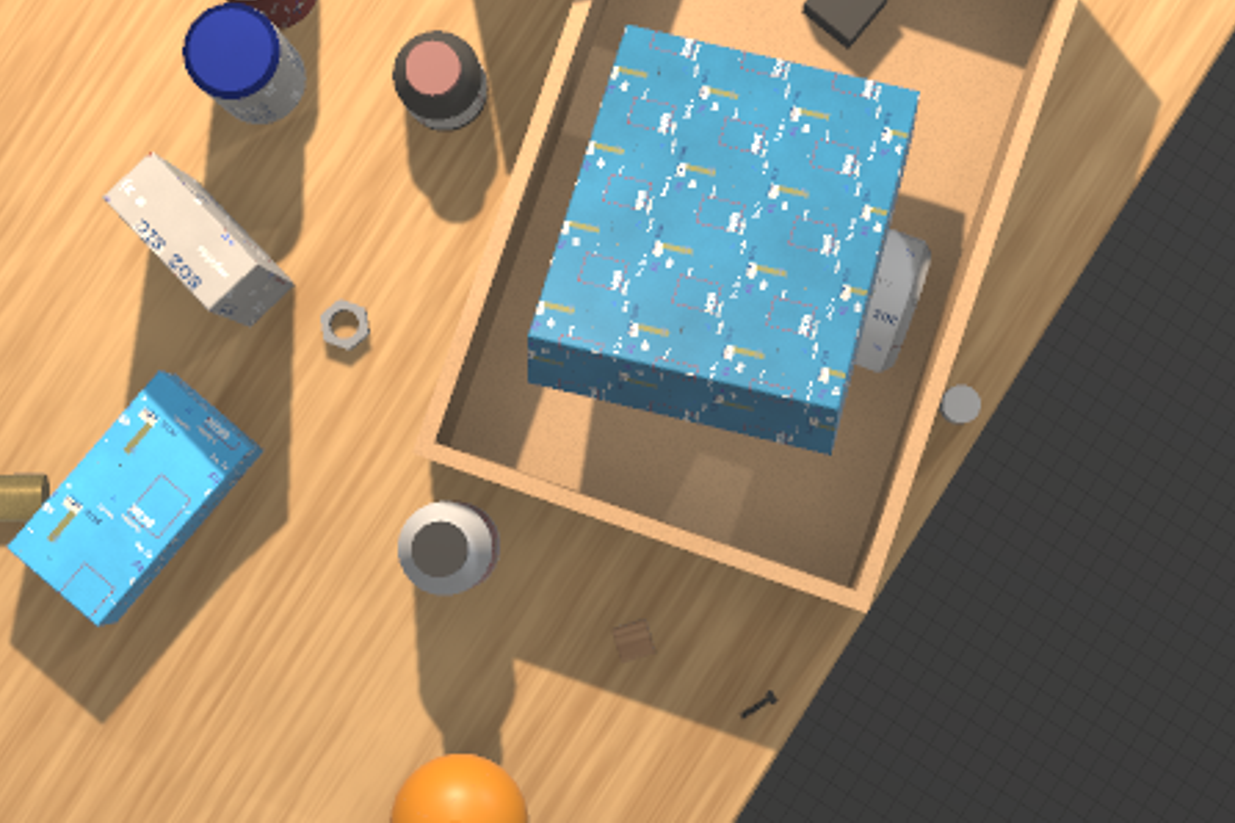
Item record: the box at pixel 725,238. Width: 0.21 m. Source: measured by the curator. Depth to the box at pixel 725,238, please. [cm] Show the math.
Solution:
Real span: about 21.0 cm (as stated)
Edge pixels: (573, 199), (876, 275)
Span in the image = sqrt((876 - 573)^2 + (275 - 199)^2) = 312 px
Focal length: about 3500 px
Distance = focal length * real span / span in the image = 3500 * 21.0 / 312 = 235.6 cm
